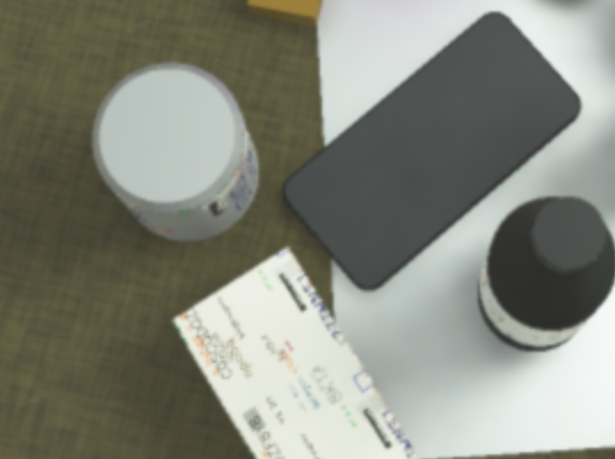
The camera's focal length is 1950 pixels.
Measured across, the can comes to 7 centimetres.
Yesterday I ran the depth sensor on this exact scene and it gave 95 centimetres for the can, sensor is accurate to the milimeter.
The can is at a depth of 95 centimetres.
